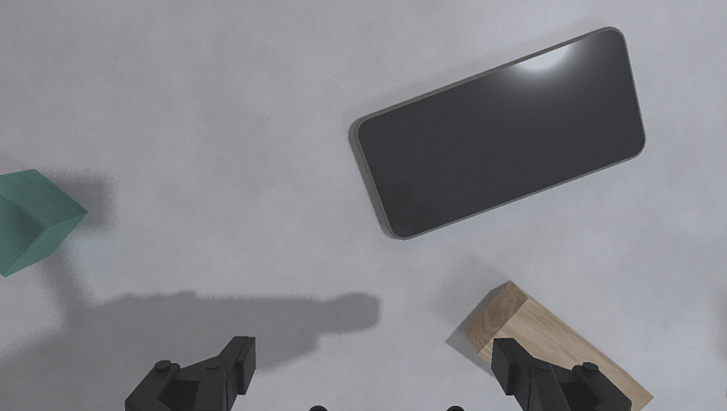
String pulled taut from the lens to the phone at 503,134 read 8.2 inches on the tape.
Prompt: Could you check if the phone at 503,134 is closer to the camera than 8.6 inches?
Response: Yes.

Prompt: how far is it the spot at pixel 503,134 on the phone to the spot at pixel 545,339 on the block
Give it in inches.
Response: Roughly 4.1 inches.

